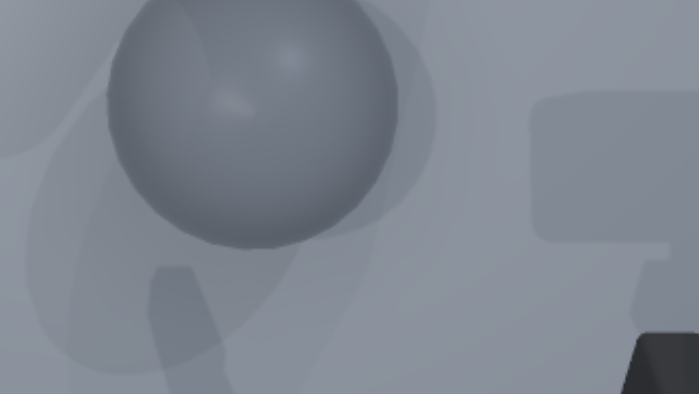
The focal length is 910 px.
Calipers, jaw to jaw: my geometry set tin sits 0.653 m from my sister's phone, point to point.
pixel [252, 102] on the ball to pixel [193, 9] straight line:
0.02 m.
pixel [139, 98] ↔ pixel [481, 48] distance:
0.089 m.
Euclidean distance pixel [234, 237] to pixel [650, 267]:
0.114 m.
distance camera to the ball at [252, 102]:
0.151 m.
